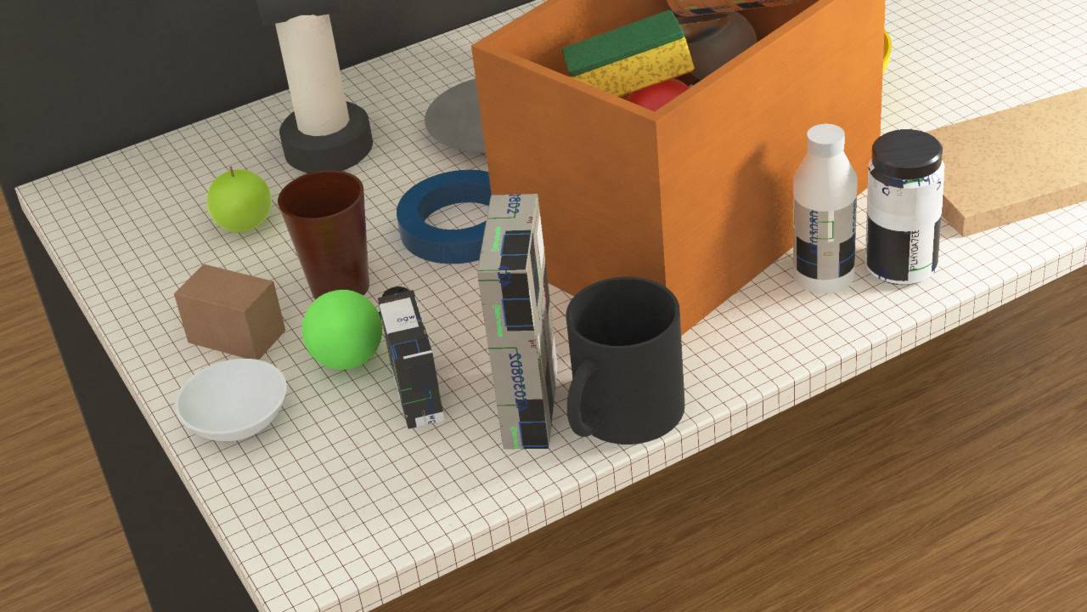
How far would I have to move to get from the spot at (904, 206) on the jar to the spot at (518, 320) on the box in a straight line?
0.36 metres.
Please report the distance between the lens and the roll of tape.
1.57 metres.
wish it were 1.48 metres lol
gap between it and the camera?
1.57 metres.
